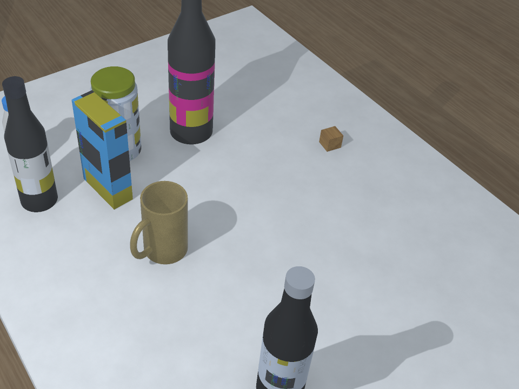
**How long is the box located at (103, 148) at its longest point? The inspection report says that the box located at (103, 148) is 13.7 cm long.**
13.7 cm

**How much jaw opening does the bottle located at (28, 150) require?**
4.3 cm

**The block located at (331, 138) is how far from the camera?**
87.1 cm

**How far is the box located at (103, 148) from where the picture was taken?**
75.9 cm

